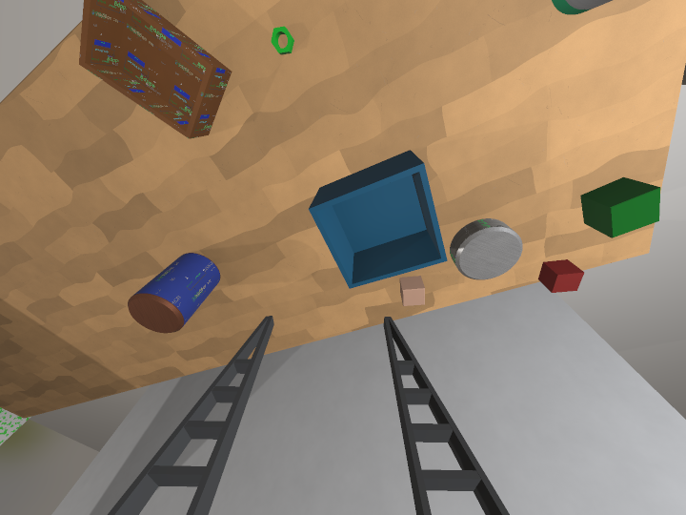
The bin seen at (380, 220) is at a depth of 34.5 centimetres.
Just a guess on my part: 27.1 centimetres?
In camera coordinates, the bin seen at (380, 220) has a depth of 34.5 centimetres.
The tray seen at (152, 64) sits 26.6 centimetres from the camera.
